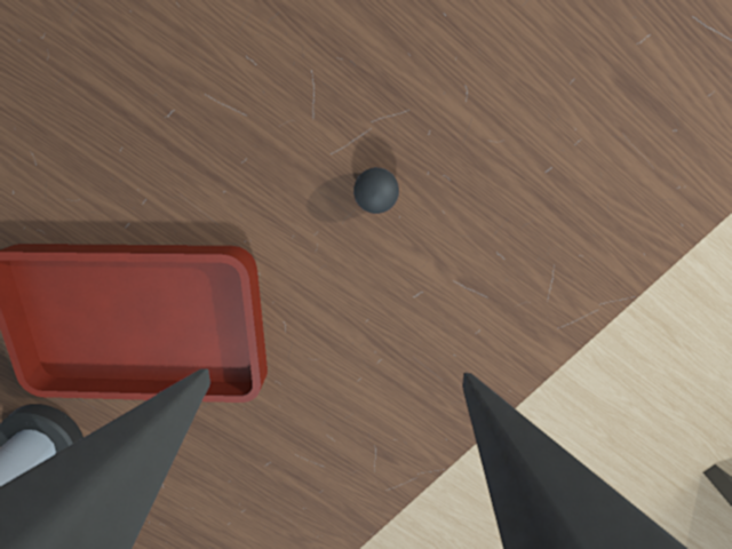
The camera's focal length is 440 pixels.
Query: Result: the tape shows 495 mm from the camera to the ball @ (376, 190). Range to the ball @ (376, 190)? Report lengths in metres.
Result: 0.495
